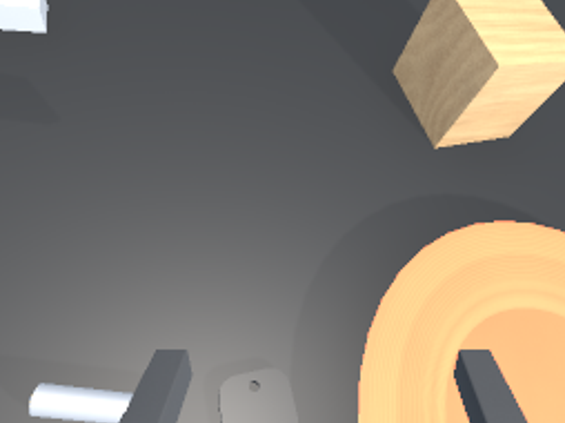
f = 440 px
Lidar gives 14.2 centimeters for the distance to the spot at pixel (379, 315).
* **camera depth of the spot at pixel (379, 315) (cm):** 14.2
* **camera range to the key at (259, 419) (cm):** 12.7
